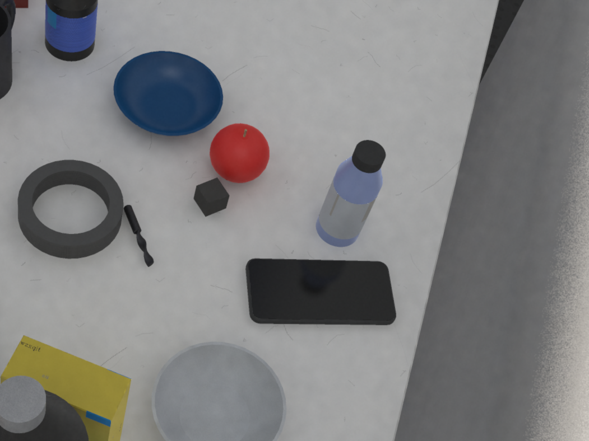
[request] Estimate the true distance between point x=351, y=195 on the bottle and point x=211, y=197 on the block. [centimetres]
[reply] 14.7 centimeters.
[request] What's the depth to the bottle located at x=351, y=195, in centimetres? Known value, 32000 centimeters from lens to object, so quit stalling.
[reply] About 103.8 centimeters, going by the photo. Is 32000 centimeters a typo?
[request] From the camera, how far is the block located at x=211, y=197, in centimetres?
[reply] 108.3 centimeters.
